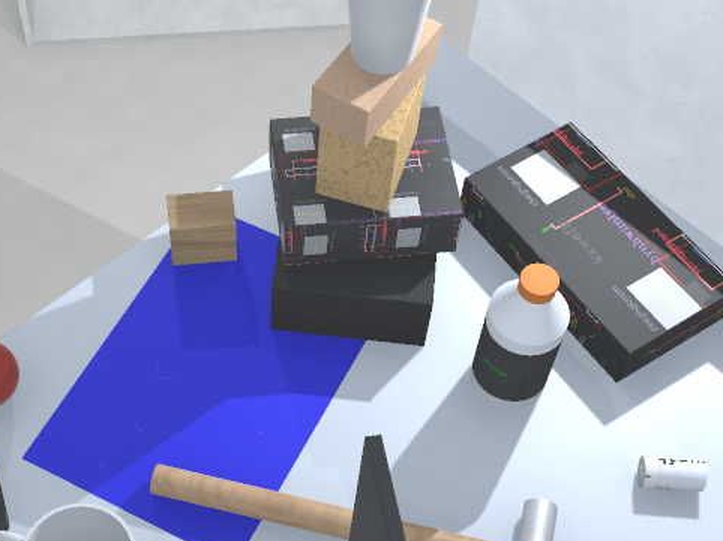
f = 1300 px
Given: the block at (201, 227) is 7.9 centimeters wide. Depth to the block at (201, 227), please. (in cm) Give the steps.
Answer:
Real span ≈ 7.9 cm (given)
Edges: (169, 230), (235, 224)
Span in pixels = √((235 − 169)² + (230 − 224)²) = 66 px
Depth = focal length × real span / span in pixels = 1300 × 7.9 / 66 = 155.6 cm
